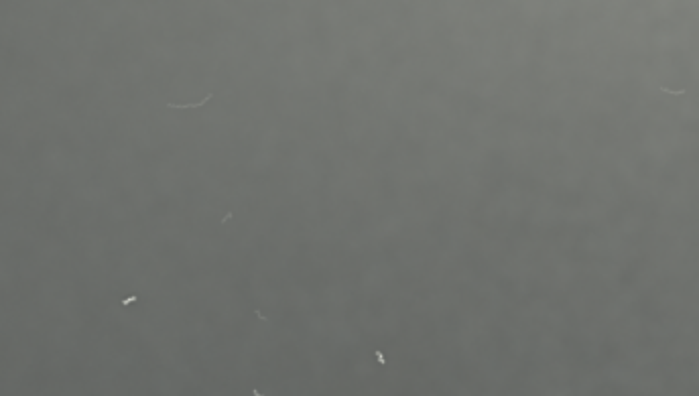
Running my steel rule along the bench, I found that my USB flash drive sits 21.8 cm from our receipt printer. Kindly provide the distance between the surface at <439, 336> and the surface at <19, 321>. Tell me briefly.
Approximately 8.5 cm.
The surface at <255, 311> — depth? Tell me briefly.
Approximately 28.3 cm.
